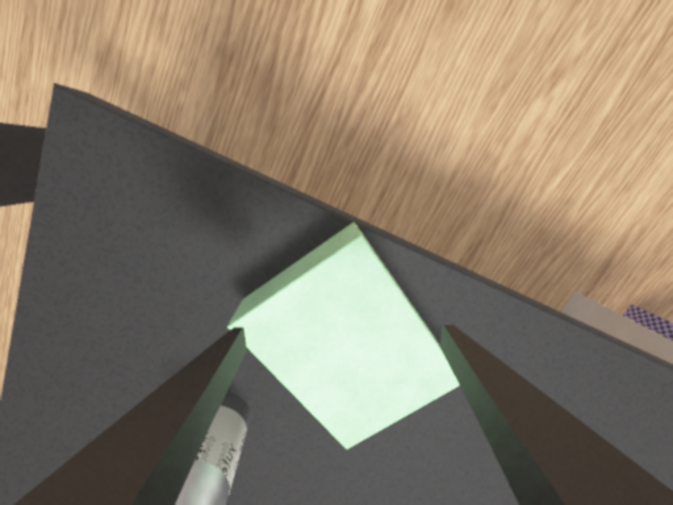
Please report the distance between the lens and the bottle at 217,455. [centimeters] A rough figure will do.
20 cm
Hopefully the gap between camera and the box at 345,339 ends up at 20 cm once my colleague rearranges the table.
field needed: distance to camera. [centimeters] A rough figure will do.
19 cm
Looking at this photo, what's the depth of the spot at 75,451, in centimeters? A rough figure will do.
25 cm
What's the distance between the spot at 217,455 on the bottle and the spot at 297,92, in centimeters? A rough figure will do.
83 cm
